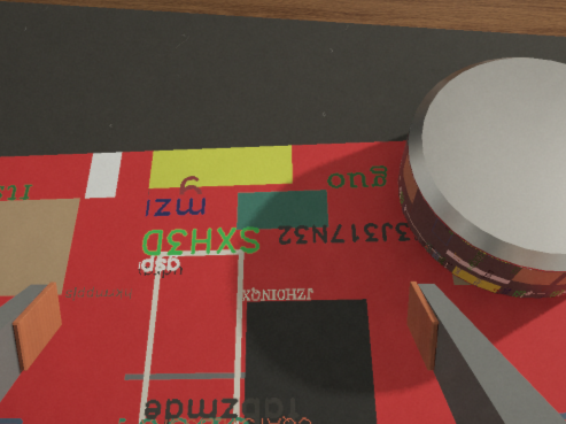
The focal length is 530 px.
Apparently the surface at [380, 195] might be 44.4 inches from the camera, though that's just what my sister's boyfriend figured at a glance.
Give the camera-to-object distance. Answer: 8.3 inches
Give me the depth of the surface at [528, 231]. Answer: 6.4 inches
